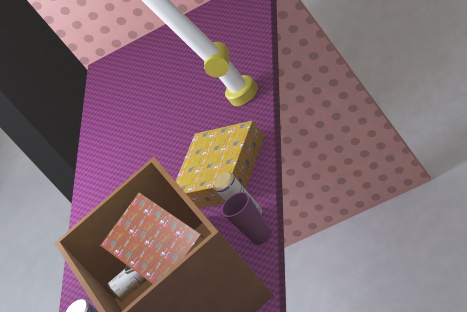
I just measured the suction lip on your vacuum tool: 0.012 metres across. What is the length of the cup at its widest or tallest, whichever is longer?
0.13 metres
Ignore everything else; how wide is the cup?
0.06 metres
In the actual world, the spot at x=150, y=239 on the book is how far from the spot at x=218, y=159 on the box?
0.4 metres
